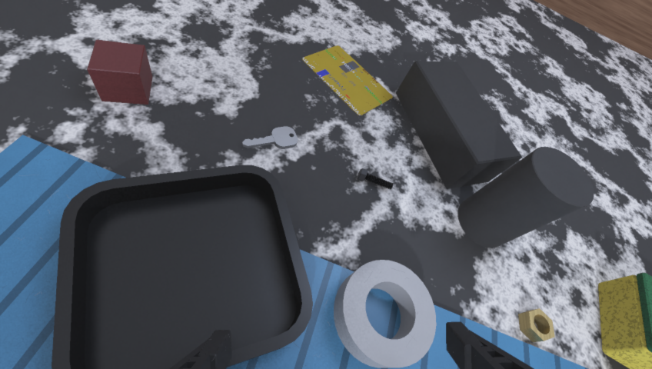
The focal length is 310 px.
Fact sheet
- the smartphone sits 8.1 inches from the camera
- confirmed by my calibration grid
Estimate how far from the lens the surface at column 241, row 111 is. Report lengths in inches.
10
